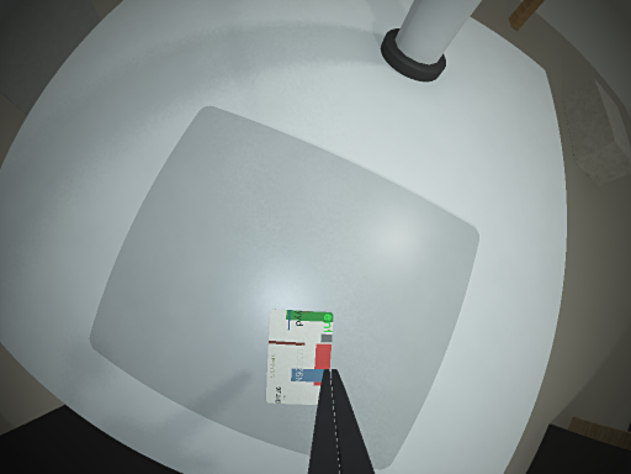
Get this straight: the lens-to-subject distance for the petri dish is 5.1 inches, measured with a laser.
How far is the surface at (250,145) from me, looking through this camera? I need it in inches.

9.8

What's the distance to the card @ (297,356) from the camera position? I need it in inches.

8.7

